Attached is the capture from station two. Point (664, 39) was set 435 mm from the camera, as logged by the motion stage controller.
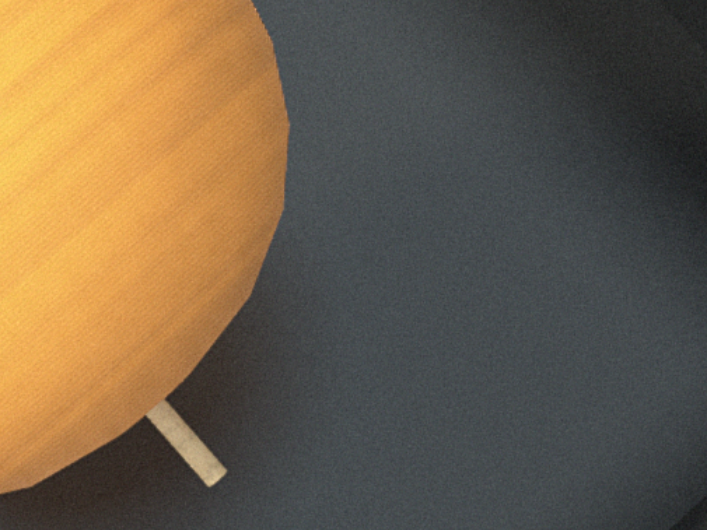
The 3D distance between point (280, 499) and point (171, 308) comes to 123 mm.
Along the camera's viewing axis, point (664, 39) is 435 mm out.
